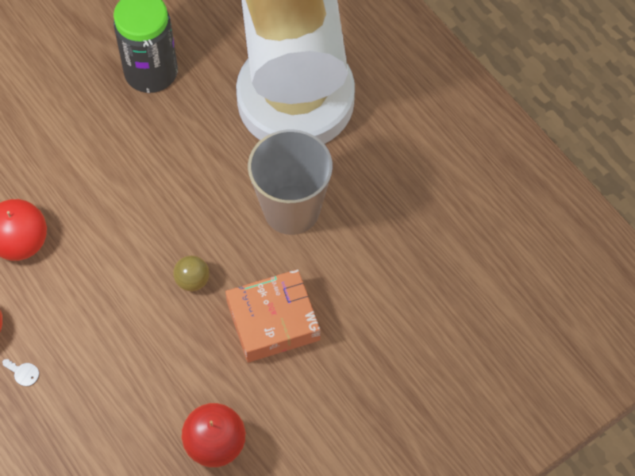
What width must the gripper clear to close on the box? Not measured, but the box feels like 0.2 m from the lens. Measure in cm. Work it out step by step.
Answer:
Distance from the camera ~ 166.0 cm
Edge pixels: (235, 327), (310, 303)
Size in pixels = sqrt((310 - 235)**2 + (327 - 303)**2) = 79 px
Focal length ~ 1530 px
Real size = distance from the camera * size in pixels / focal length = 166.0 * 79 / 1530 = 8.6 cm
